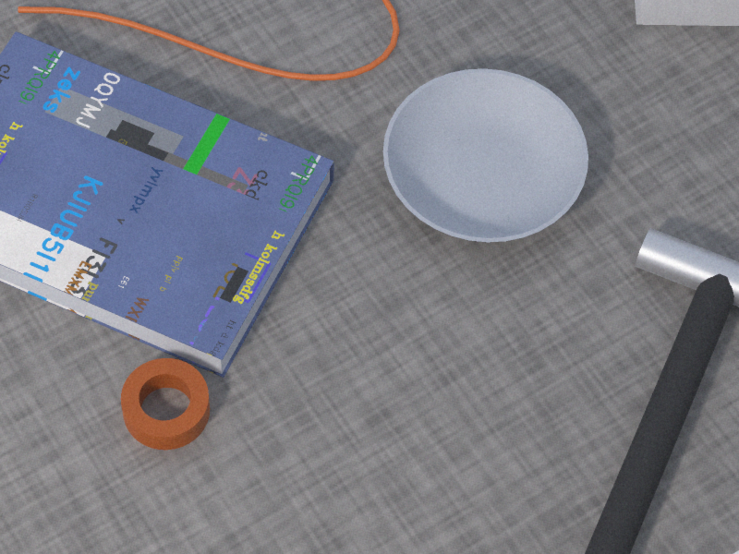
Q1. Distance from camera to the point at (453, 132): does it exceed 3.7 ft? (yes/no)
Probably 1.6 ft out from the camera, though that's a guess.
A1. yes

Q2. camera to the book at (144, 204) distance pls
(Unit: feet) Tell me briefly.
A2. Around 4.5 ft.

